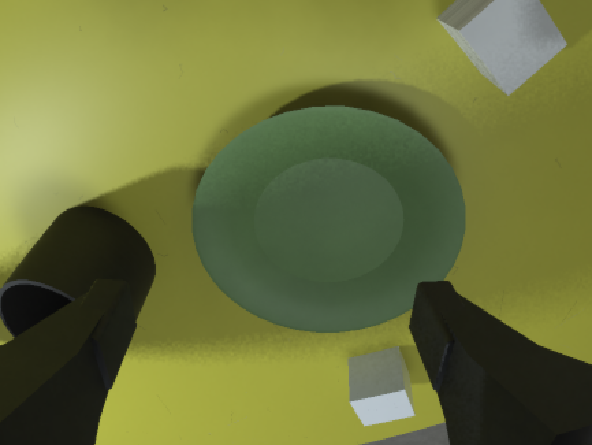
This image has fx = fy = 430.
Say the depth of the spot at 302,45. 0.209 metres
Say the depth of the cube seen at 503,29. 0.161 metres
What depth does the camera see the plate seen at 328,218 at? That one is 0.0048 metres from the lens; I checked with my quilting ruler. That 0.0048 metres doesn't fit this picture. I'd estimate 0.264 metres.
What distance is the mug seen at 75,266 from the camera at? 0.228 metres
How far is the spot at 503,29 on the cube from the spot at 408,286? 0.173 metres
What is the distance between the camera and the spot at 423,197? 0.245 metres
